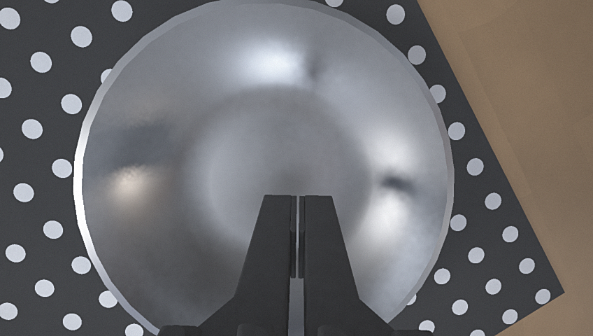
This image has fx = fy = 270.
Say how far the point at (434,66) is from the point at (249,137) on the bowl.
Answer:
103 mm.
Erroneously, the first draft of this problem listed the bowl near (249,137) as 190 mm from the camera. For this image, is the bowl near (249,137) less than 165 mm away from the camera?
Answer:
Yes.
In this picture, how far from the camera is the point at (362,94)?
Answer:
124 mm.
